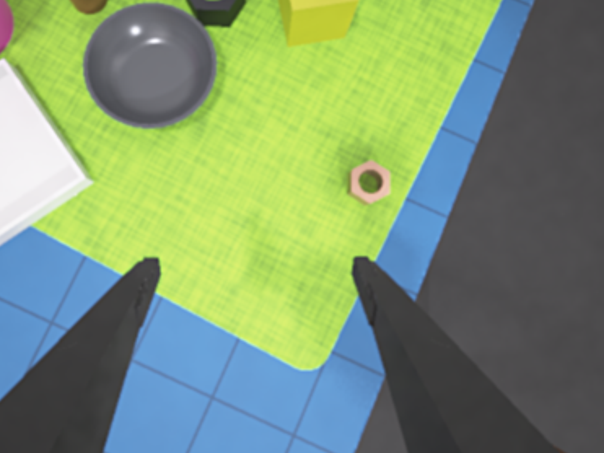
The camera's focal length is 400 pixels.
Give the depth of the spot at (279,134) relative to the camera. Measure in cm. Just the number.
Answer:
28.5
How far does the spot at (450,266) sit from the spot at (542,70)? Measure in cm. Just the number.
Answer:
62
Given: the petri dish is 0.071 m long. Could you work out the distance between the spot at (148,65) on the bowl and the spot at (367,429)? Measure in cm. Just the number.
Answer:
101.9
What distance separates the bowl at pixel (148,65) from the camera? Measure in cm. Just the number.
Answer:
27.5
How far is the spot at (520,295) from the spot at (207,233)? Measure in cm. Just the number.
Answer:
107
